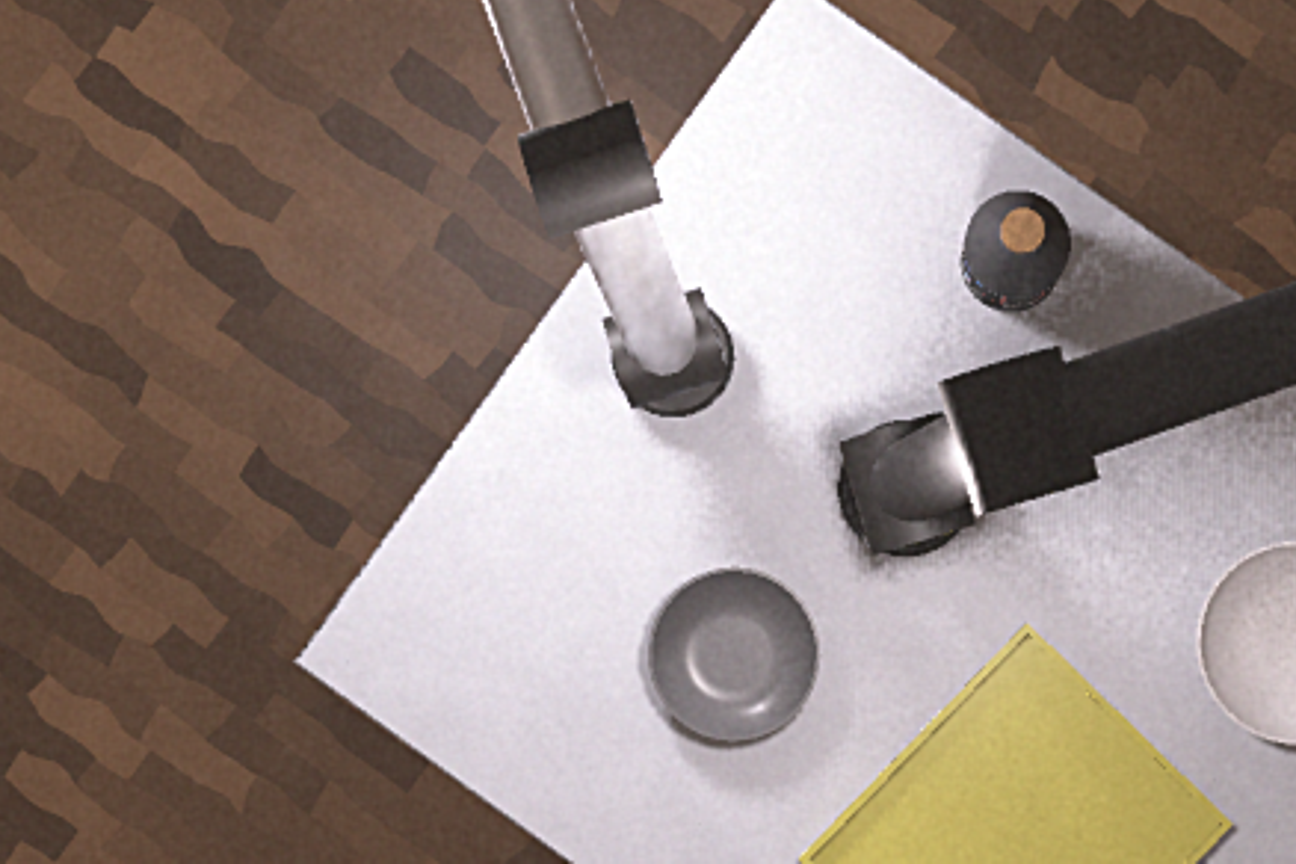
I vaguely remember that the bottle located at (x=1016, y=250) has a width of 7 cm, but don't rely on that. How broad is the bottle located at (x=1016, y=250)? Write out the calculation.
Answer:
Depth ≈ 321.1 cm
Endpoints: (965, 234), (1063, 267)
Size in pixels = sqrt((1063 - 965)^2 + (267 - 234)^2) = 103 px
Focal length ≈ 4520 px
Actual size = depth * size in pixels / focal length = 321.1 * 103 / 4520 = 7.3 cm
